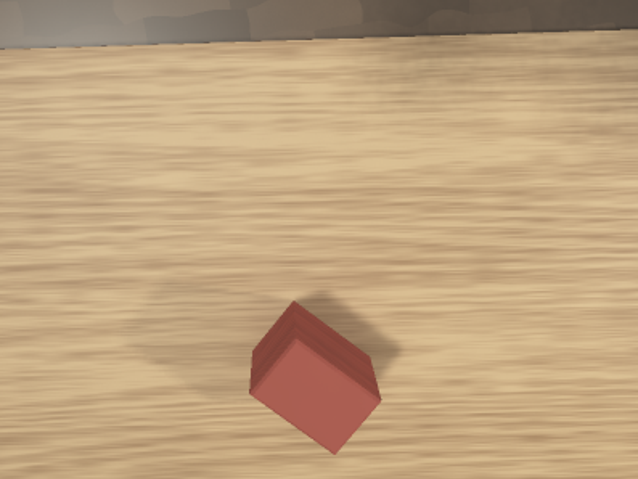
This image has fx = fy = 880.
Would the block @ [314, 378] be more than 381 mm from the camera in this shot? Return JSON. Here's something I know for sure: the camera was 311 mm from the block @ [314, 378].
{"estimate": false}
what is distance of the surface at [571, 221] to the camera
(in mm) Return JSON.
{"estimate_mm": 344}
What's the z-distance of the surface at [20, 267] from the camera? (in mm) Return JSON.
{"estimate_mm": 339}
